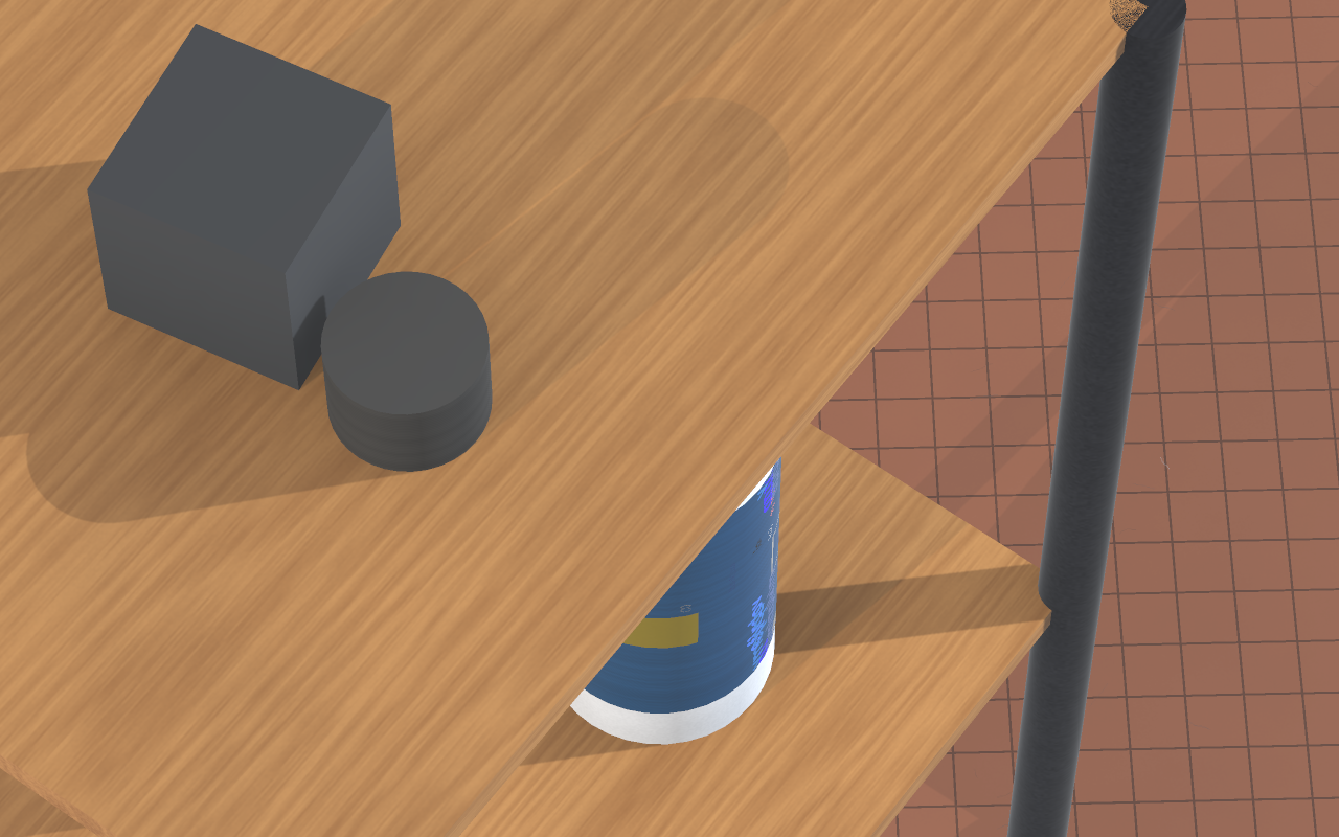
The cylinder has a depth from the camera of 936 millimeters.
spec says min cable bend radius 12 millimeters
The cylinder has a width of 29 millimeters.
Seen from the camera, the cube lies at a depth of 931 millimeters.
